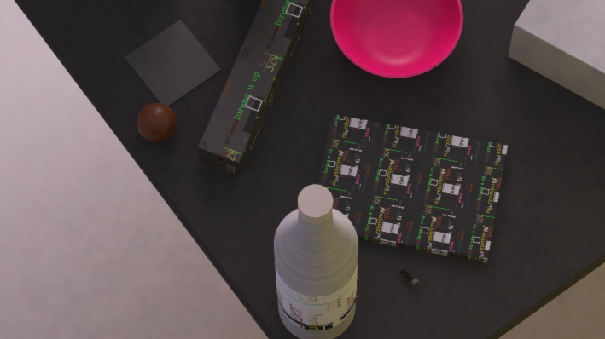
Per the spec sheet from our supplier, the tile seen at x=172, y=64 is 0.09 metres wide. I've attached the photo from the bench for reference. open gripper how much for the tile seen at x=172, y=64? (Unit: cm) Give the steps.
True size ~ 9.0 cm (from the question)
So the width is 9.0 cm.
